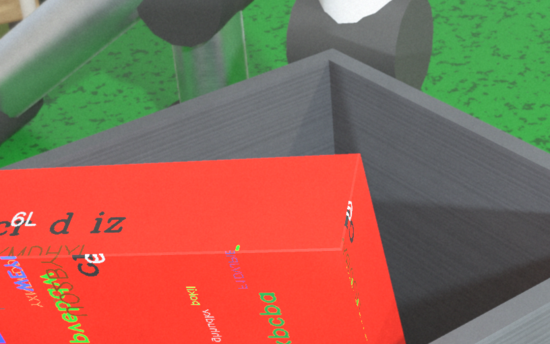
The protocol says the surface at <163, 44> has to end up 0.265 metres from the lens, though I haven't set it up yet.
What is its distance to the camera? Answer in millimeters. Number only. 1390
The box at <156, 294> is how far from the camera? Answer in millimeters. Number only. 519
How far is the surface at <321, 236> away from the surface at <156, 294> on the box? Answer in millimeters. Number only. 85
